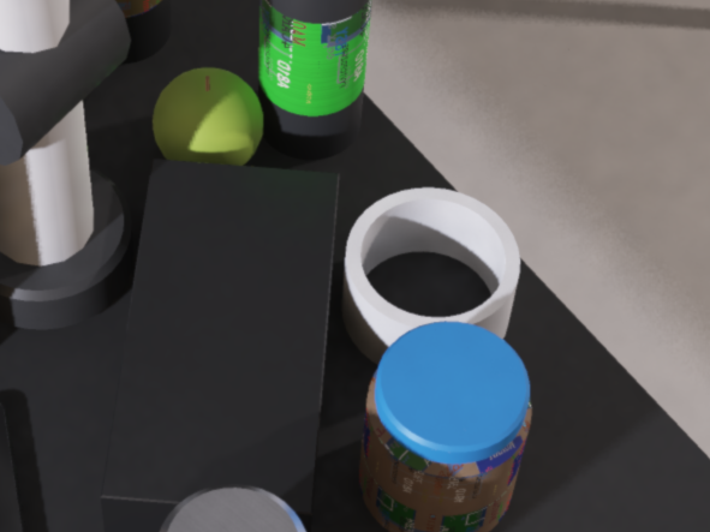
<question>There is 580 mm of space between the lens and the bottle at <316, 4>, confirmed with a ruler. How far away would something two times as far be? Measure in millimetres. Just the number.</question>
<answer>1160</answer>
